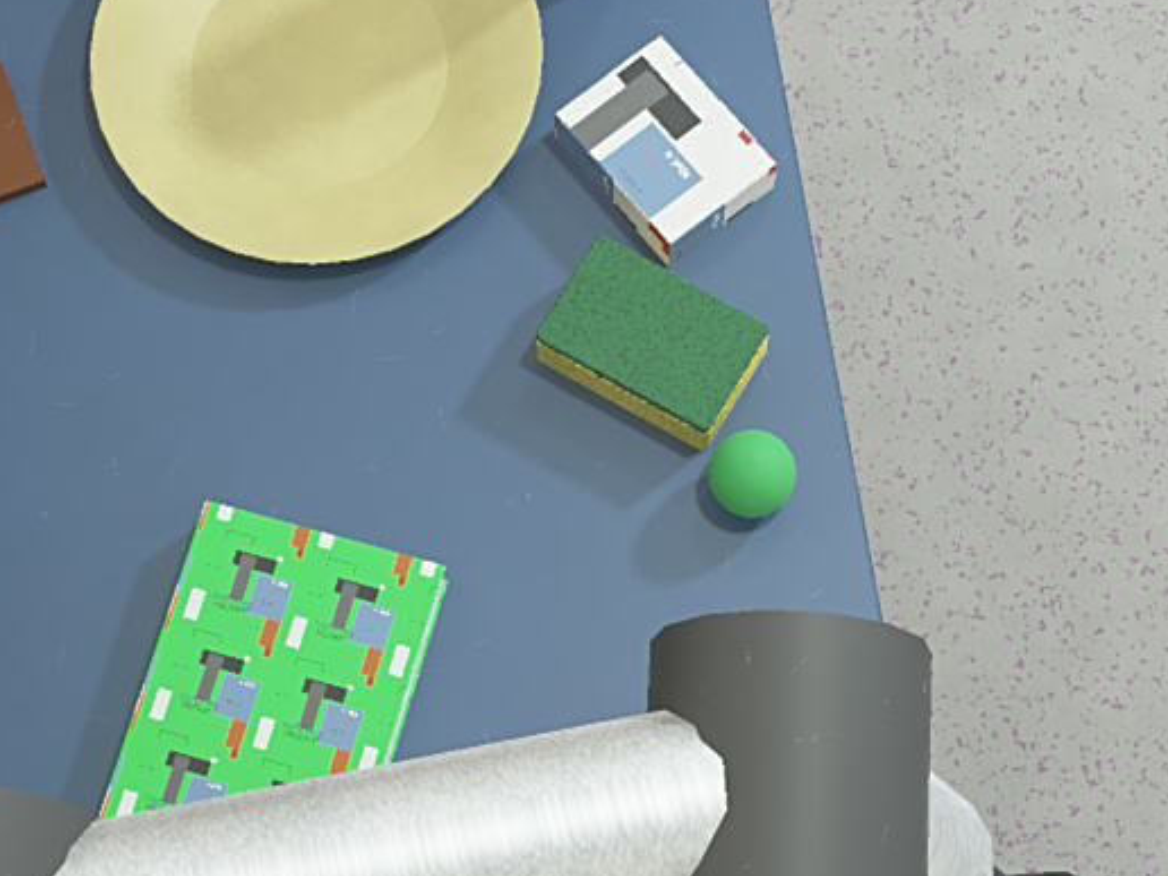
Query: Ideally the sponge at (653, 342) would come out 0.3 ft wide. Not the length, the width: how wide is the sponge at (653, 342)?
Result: Around 0.2 ft
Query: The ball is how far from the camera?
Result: Around 4.6 ft
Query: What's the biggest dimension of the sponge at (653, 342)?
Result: Around 0.3 ft
